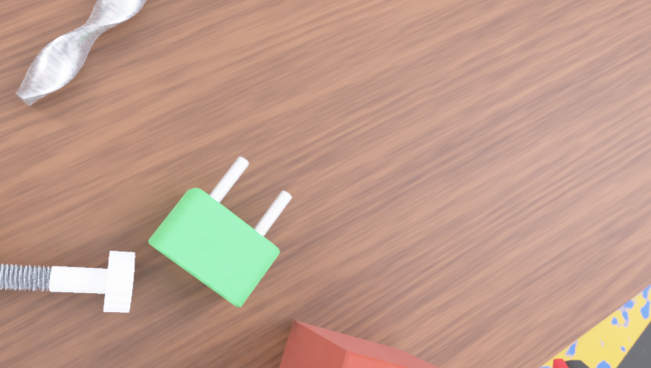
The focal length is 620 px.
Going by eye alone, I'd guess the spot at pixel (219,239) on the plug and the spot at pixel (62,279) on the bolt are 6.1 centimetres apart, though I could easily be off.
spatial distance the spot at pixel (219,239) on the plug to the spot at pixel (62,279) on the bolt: 4.9 centimetres
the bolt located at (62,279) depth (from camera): 19.2 centimetres
